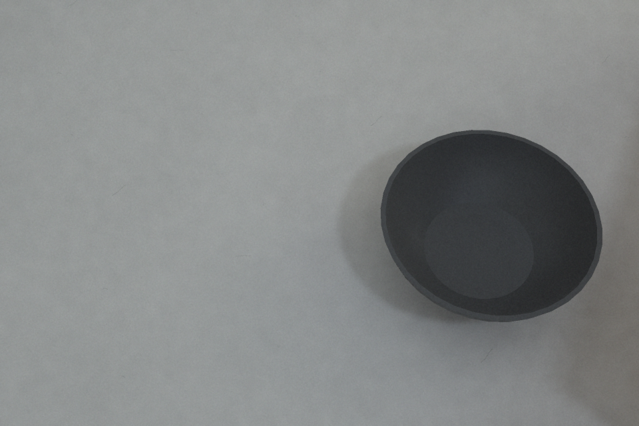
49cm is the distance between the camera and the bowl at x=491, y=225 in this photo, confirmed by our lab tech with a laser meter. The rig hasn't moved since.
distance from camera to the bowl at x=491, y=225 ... 49cm
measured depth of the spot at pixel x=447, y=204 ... 49.6cm
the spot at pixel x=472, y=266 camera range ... 47.5cm
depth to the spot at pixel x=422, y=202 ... 48.7cm
